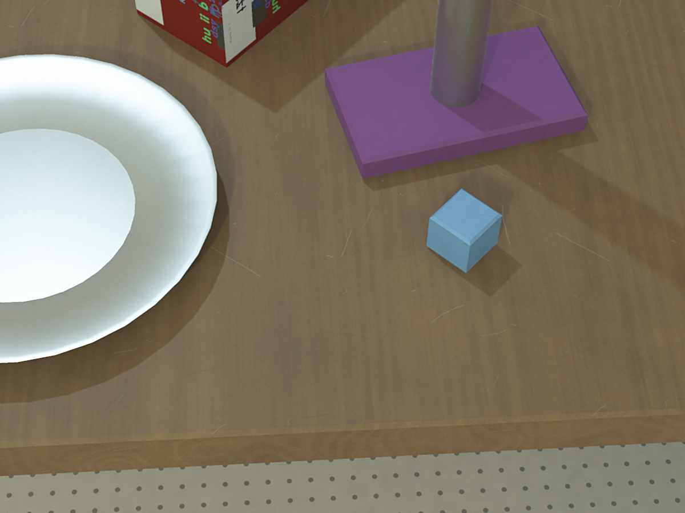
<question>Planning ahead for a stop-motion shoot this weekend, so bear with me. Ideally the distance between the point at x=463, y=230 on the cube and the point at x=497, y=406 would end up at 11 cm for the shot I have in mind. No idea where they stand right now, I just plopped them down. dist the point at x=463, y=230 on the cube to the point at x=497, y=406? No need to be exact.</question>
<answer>8 cm</answer>
